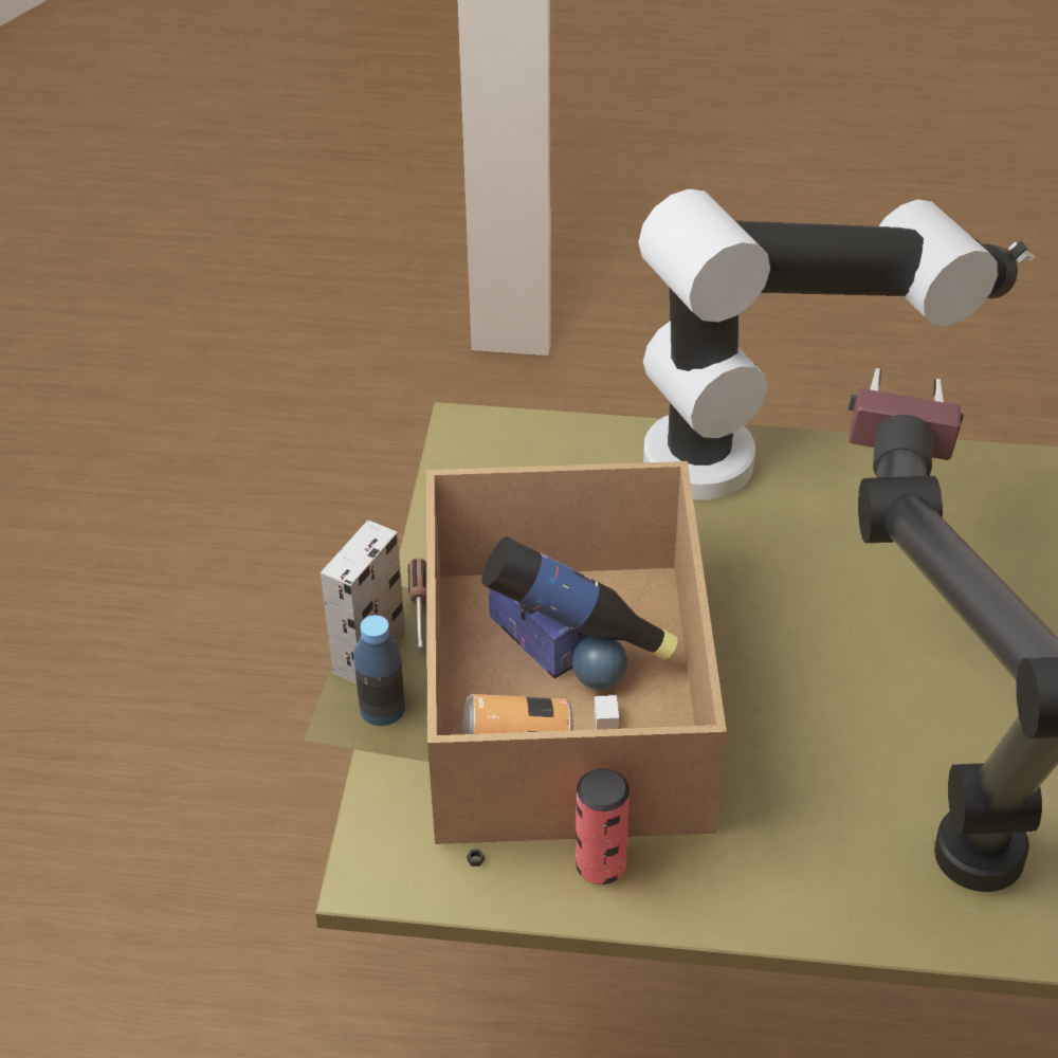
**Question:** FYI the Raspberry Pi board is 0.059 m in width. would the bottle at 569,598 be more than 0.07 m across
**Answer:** Nope

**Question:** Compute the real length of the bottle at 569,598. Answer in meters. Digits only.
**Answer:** 0.24

